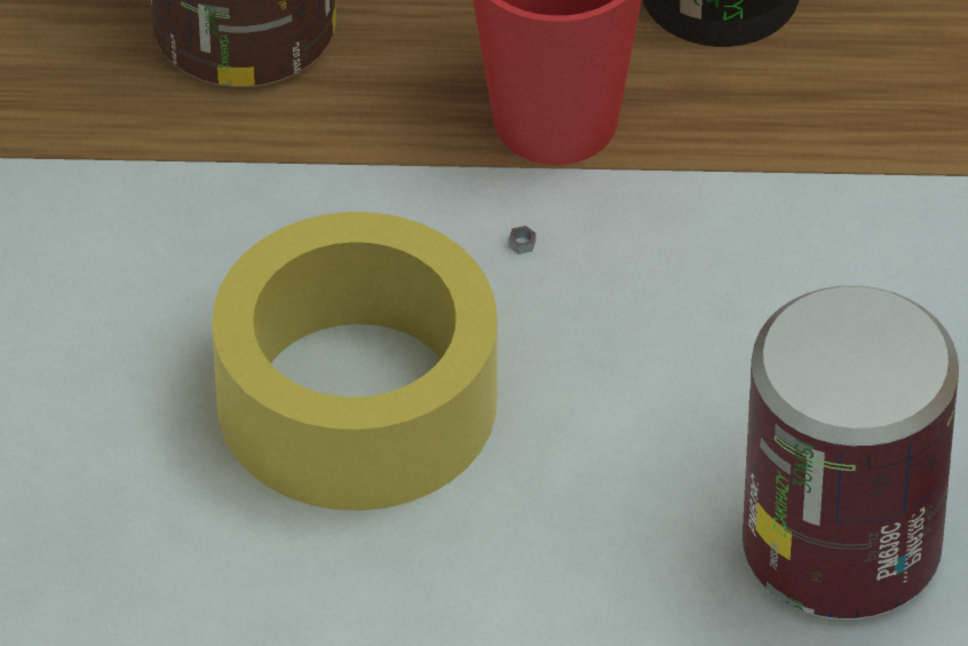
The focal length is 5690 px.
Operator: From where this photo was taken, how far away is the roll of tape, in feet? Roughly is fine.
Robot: about 7 ft
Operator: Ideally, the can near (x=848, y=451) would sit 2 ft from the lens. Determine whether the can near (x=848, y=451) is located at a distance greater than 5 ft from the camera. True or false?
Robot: true
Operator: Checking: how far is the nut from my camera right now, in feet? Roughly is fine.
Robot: about 7 ft
